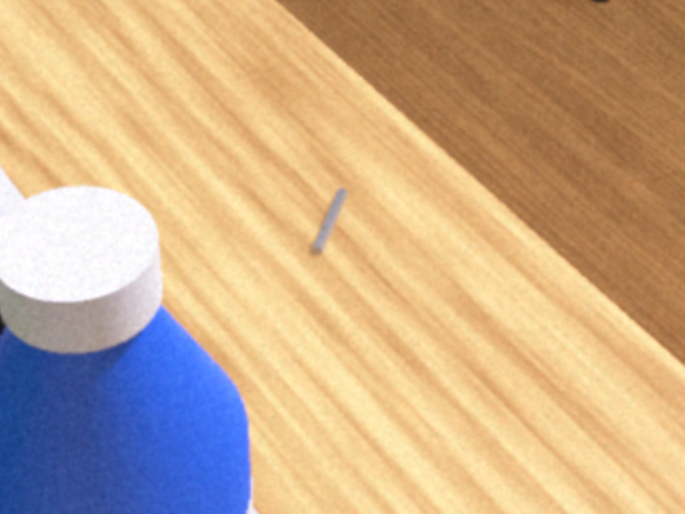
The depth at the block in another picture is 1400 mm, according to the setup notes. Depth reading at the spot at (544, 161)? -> Roughly 1818 mm.
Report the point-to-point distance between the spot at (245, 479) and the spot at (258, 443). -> Roughly 159 mm.
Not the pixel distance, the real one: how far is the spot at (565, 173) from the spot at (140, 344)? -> Roughly 1539 mm.
